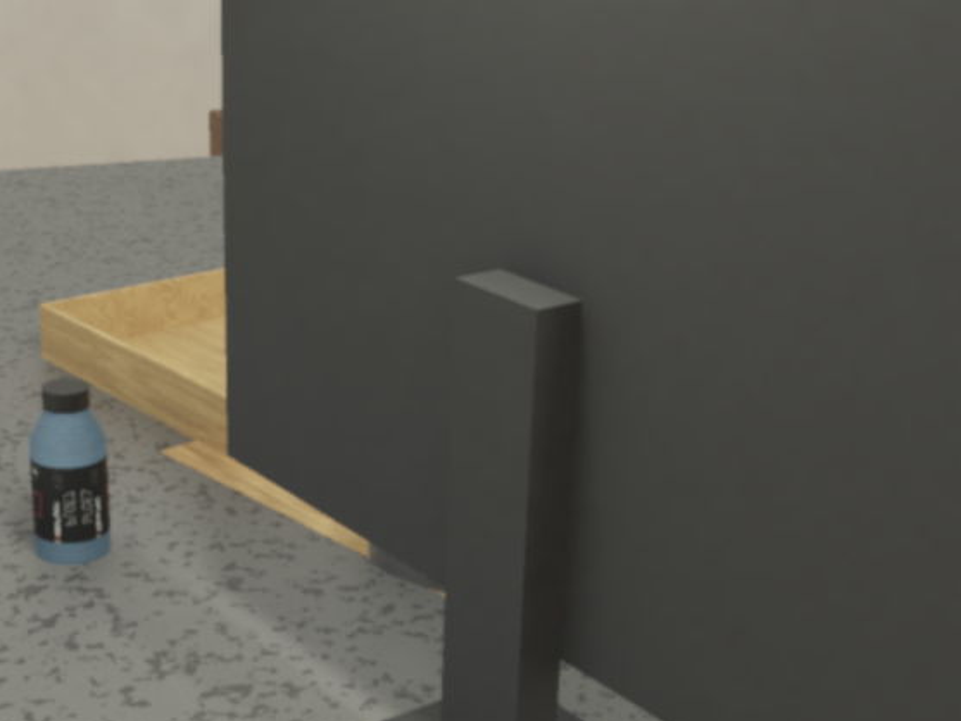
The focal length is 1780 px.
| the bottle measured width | 4.7 centimeters |
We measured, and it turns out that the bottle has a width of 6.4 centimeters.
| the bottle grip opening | 6.4 centimeters |
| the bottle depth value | 151.3 centimeters |
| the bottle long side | 16.1 centimeters |
